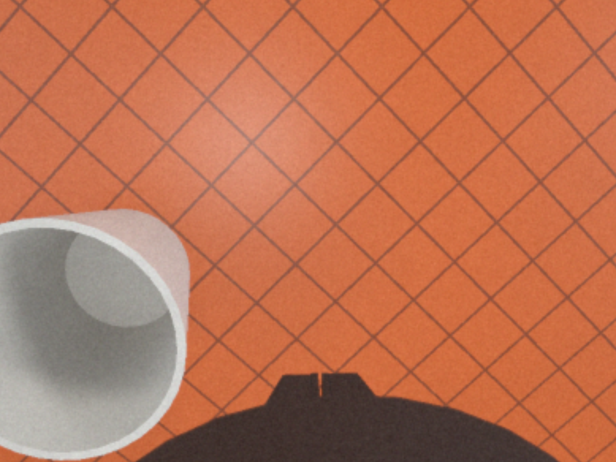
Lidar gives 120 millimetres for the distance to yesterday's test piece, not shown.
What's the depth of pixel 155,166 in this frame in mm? 261 millimetres
